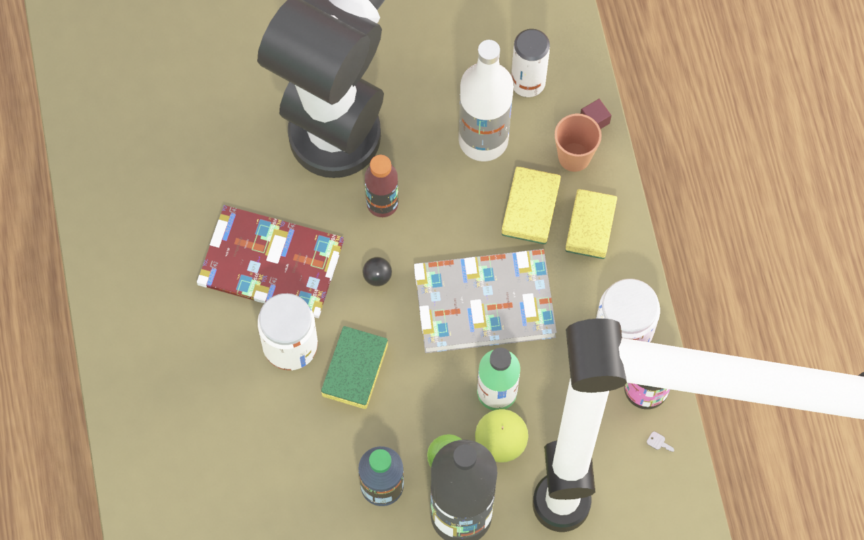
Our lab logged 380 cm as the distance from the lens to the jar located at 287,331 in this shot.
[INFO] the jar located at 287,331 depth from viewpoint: 380 cm
